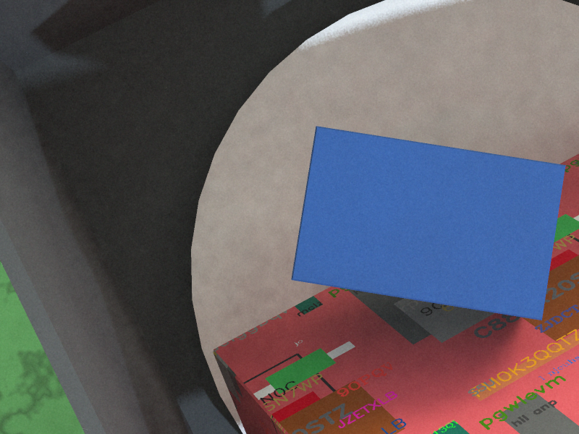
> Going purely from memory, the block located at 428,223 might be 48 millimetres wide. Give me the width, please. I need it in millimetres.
49
